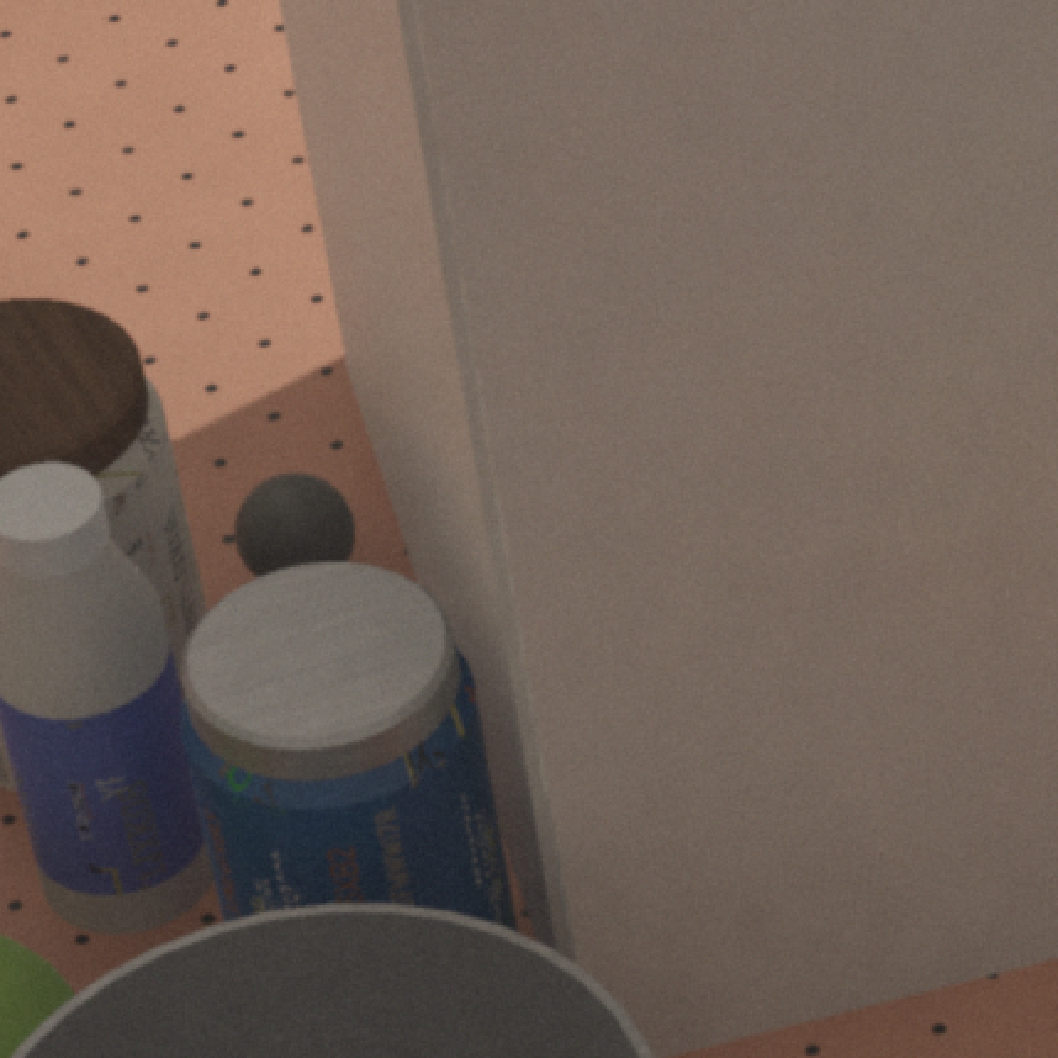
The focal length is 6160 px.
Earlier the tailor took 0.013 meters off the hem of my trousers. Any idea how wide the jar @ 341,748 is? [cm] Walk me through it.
Depth ≈ 155.8 cm
Endpoints: (193, 786), (482, 735)
Apparent span = √((482 - 193)² + (786 - 735)²) = 293 px
True span = depth × apparent span / focal length = 155.8 × 293 / 6160 = 7.4 cm
